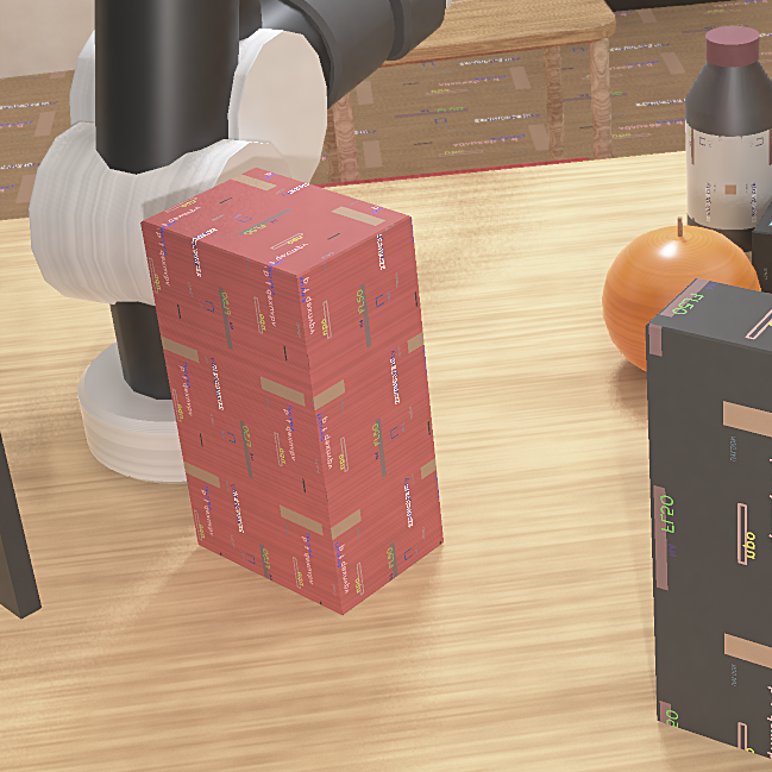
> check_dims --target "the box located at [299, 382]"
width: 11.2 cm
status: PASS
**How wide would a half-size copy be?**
5.6 cm

